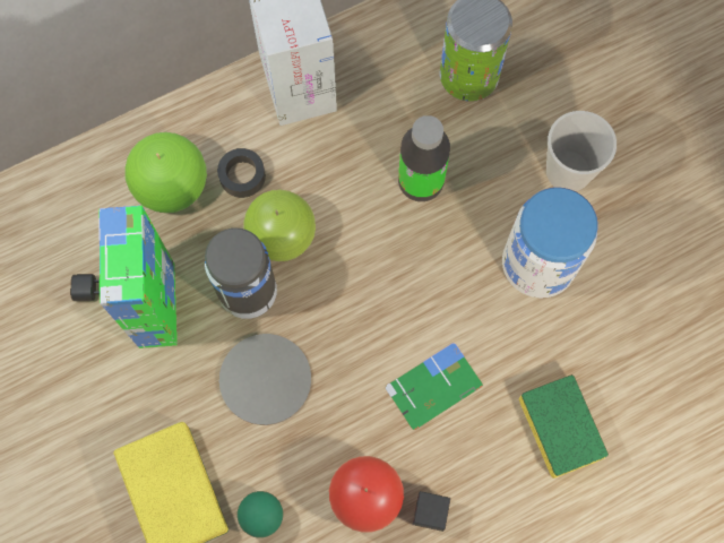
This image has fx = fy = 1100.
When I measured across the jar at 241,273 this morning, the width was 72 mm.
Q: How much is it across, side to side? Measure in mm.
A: 72 mm
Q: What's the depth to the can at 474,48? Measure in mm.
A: 1335 mm
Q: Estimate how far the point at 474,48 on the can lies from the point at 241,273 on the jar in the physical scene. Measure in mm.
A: 396 mm
